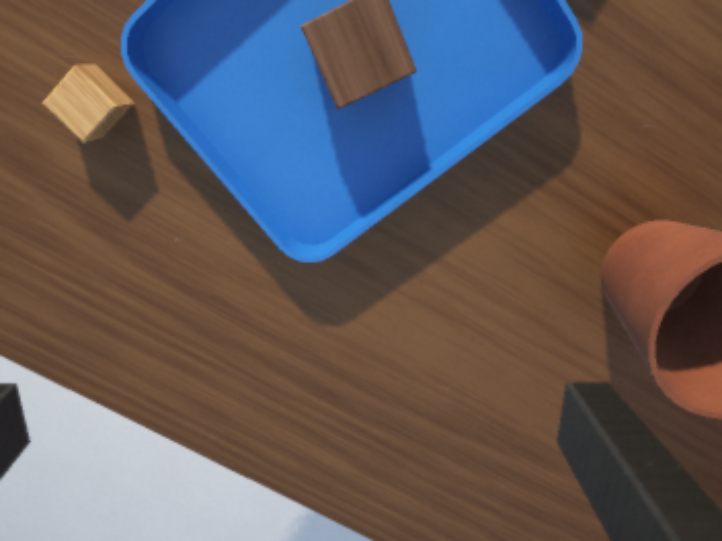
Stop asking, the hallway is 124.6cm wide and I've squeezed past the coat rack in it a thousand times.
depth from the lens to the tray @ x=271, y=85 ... 32.1cm
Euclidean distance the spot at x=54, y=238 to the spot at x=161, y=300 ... 7.3cm
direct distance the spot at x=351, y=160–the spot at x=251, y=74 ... 7.2cm
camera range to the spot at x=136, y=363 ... 38cm
